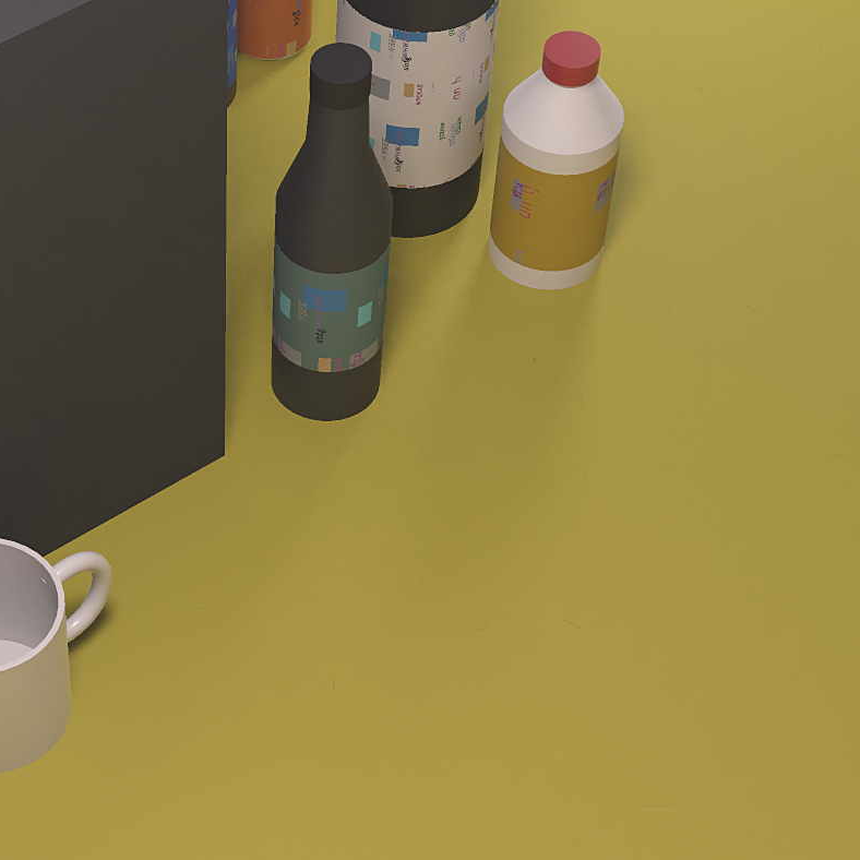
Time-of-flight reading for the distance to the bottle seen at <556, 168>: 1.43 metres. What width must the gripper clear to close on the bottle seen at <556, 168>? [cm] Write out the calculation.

Distance from the camera ≈ 143.0 cm (your figure)
Edges: (499, 151), (616, 168)
Span in the image = √((616 - 499)² + (168 - 151)²) = 118 px
Focal length ≈ 2630 px
True span = distance from the camera · span in the image / focal length = 143.0 · 118 / 2630 = 6.4 cm
